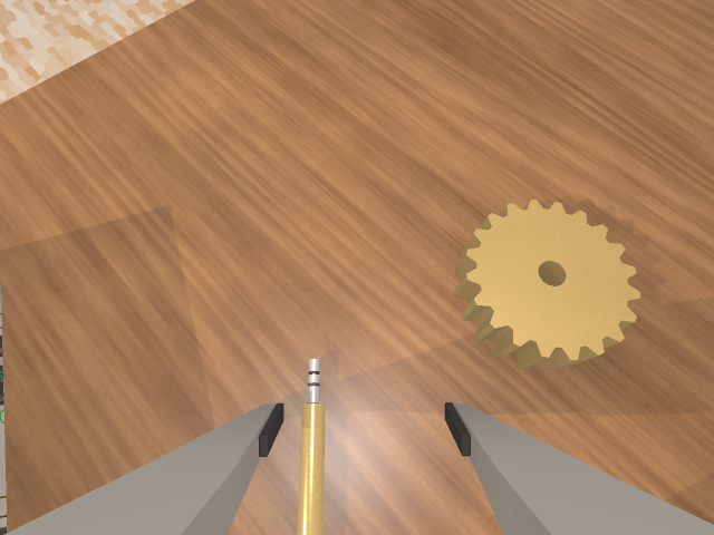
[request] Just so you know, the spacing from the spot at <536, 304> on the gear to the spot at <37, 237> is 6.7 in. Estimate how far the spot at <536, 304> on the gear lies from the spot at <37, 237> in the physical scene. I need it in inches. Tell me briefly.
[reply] No need to estimate: it's 6.7 in.
